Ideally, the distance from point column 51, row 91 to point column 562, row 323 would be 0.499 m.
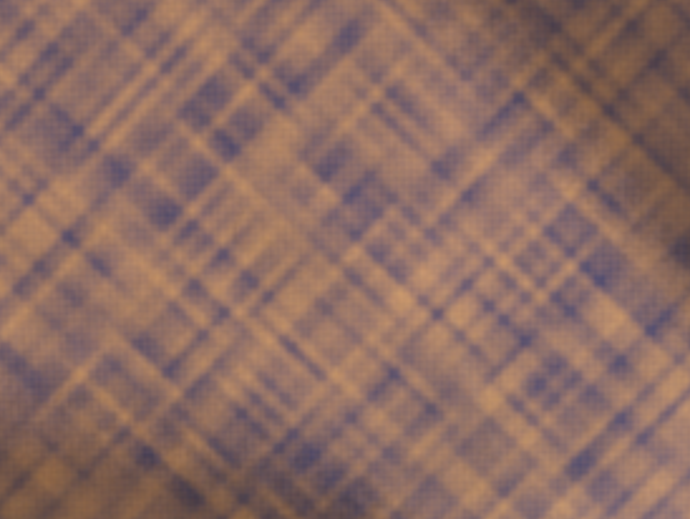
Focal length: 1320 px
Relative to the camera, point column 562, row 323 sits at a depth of 0.223 m.
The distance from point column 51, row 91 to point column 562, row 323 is 0.092 m.
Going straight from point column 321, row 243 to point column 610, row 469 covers 0.062 m.
